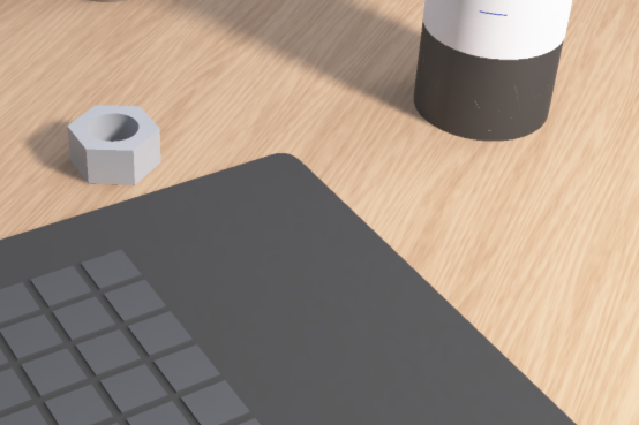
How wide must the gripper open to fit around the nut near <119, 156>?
around 3.6 cm

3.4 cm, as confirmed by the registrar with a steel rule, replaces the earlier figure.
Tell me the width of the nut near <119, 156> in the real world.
3.4 cm

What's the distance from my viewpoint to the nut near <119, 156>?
around 46.7 cm

